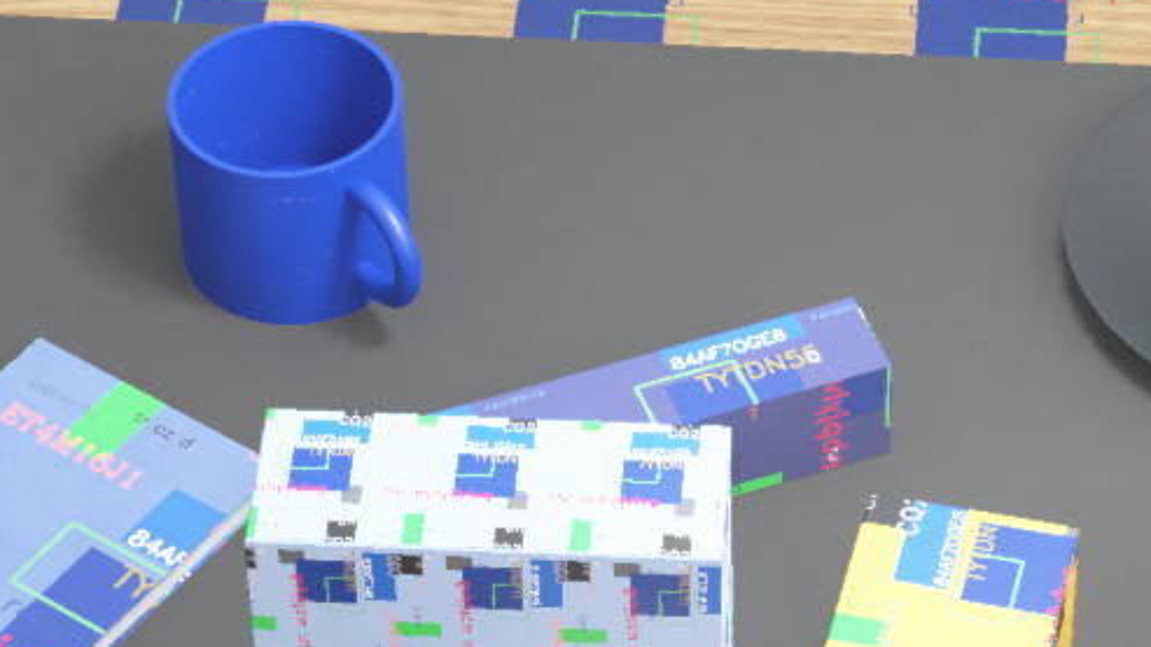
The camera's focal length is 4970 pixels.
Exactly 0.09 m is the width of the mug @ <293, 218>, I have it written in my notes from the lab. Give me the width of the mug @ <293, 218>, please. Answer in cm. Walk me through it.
Physical size = 9.0 cm (from the question)
There's nothing to calculate: the width is 9.0 cm.
